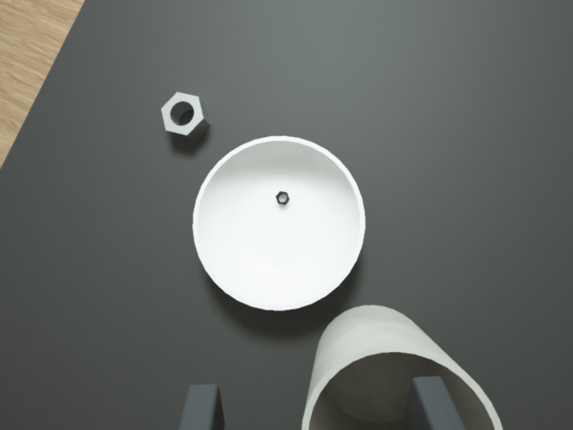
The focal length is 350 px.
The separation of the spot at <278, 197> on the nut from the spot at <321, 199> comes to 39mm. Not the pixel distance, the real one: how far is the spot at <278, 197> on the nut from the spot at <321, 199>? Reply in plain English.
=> Straight-line distance, the spot at <278, 197> on the nut to the spot at <321, 199>: 39mm.
